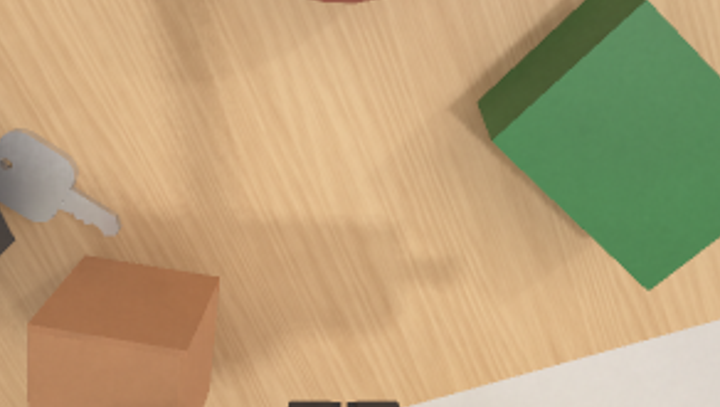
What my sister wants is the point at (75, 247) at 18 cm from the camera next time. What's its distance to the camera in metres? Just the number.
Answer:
0.247
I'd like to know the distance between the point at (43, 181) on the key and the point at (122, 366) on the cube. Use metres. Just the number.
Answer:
0.067
